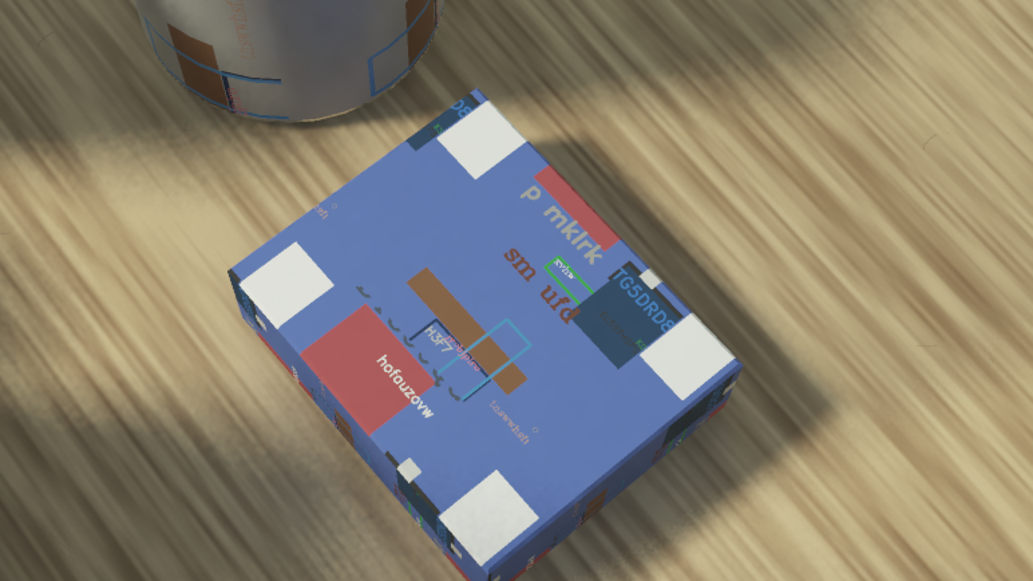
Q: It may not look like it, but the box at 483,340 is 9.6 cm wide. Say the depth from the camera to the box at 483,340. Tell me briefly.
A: The depth is 36.7 cm.
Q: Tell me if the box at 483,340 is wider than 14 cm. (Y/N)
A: N
